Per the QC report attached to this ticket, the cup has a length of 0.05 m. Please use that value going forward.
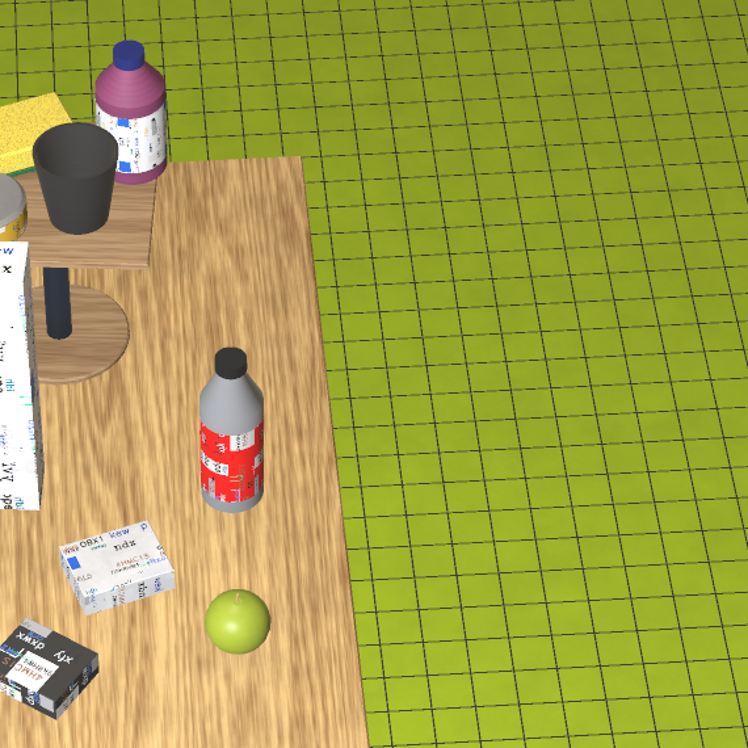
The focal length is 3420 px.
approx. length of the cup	0.05 m
